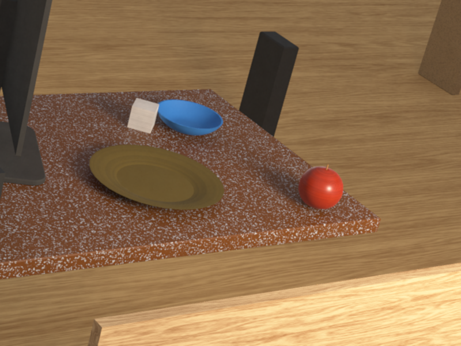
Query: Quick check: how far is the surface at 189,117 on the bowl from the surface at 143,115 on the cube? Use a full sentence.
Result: A straight line from the surface at 189,117 on the bowl to the surface at 143,115 on the cube would be 0.14 meters long.
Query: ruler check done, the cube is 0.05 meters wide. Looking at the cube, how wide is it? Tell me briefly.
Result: The width of the cube is 0.05 meters.
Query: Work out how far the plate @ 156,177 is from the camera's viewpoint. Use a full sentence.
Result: The distance between the lens and the plate @ 156,177 is 2.59 meters.
